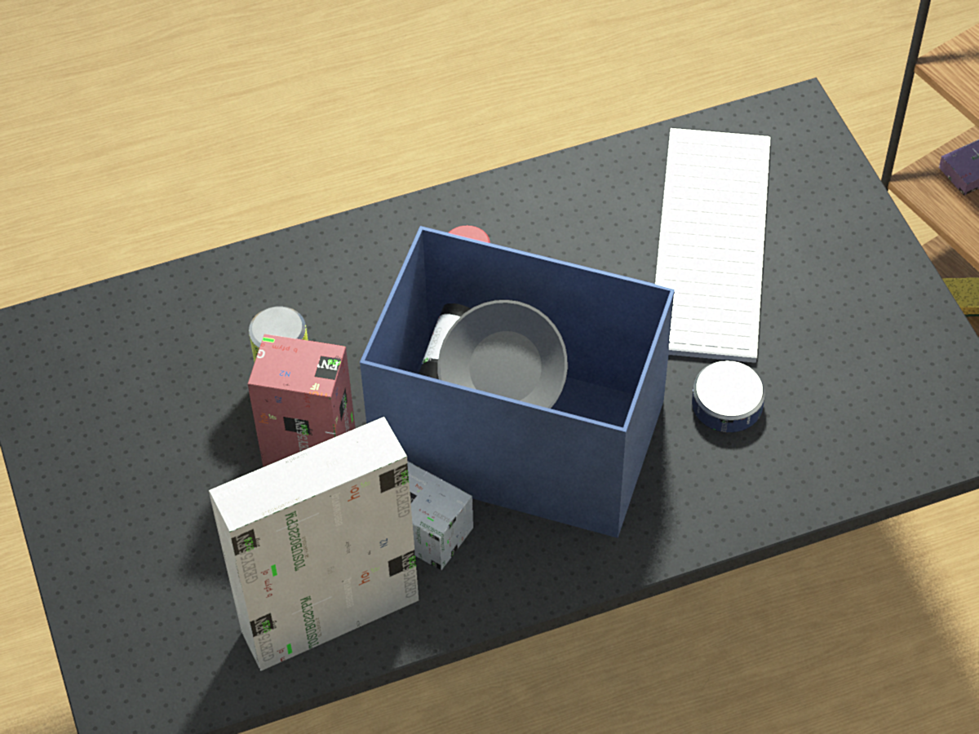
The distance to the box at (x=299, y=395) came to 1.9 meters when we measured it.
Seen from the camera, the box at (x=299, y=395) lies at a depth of 1.9 meters.
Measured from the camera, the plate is 1.9 meters away.
